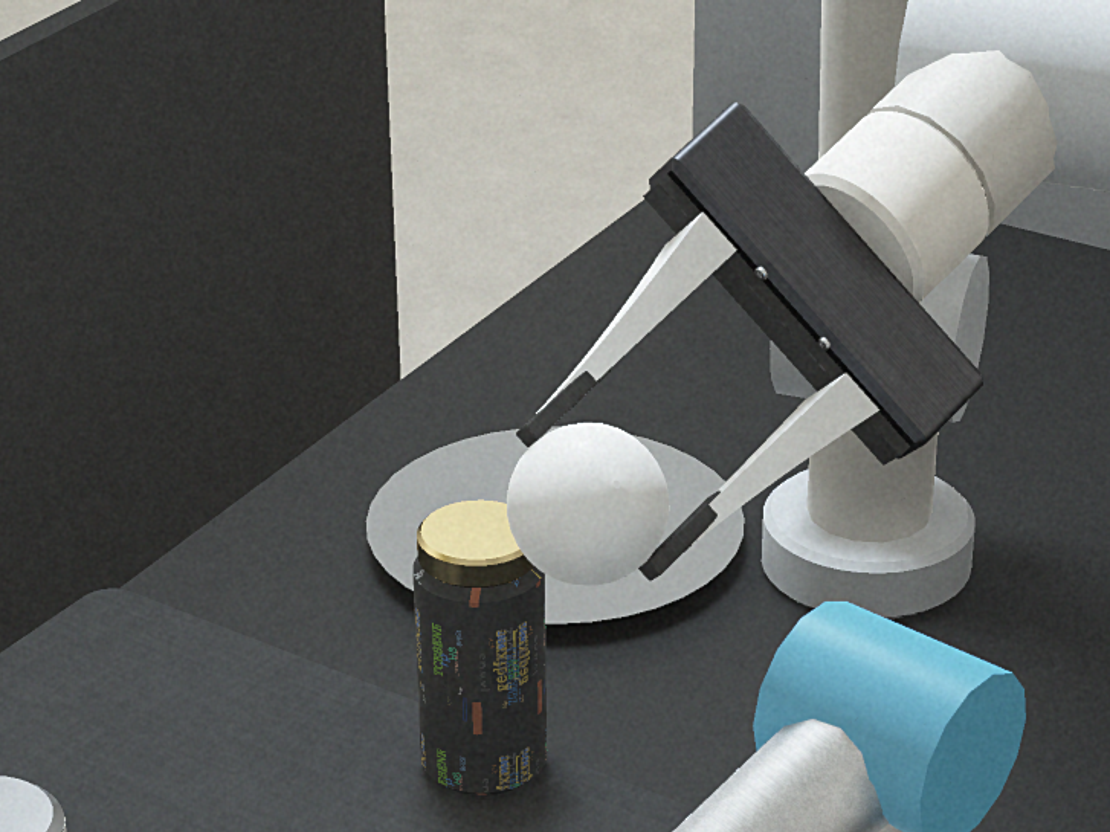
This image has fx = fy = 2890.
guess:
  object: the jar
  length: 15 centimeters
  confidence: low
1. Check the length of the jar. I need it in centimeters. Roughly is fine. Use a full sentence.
The span of the jar along its longest direction is 14 centimeters.
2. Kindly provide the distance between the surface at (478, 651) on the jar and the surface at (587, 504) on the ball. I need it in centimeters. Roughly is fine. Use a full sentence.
Between the surface at (478, 651) on the jar and the surface at (587, 504) on the ball, the distance is 33 centimeters.
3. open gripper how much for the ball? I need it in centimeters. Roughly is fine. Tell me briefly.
The width across the ball works out to 6 centimeters.
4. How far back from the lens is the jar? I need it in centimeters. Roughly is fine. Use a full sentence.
In camera coordinates, the jar has a depth of 130 centimeters.
